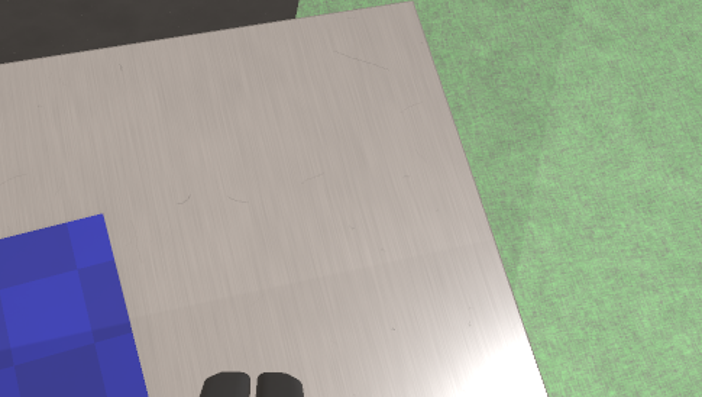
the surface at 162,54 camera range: 21.2 inches.
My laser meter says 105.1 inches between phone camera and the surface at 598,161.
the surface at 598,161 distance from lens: 105.1 inches.
